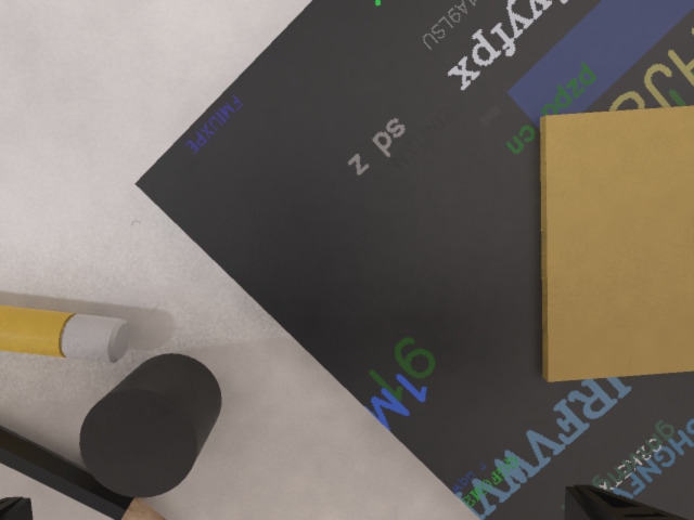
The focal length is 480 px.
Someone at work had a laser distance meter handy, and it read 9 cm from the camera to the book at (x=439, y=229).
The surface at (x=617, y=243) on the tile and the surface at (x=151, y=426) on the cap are 9 cm apart.
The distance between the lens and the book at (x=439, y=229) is 9 cm.
